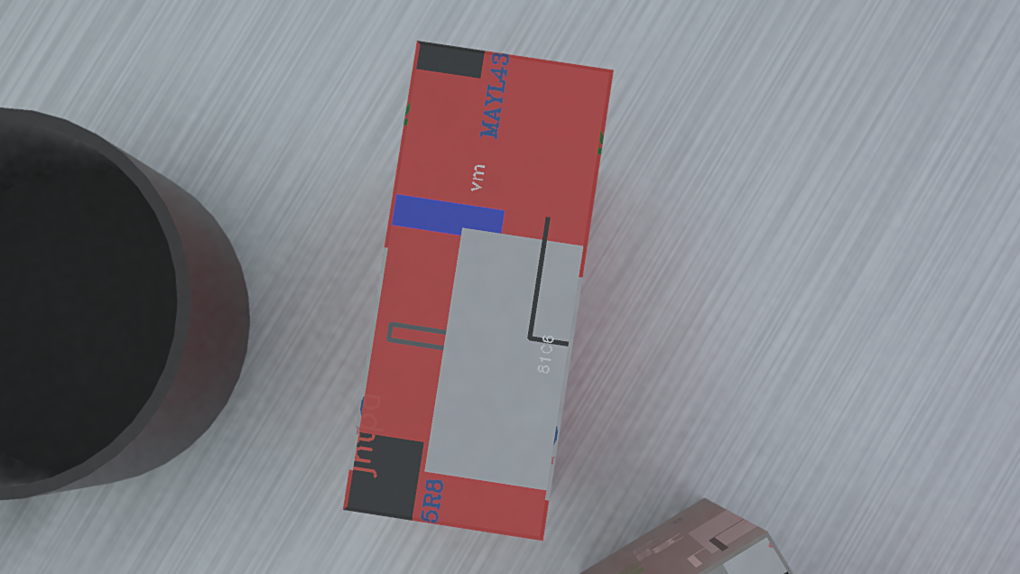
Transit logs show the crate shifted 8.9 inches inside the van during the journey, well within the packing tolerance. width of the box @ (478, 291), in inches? 1.5 inches
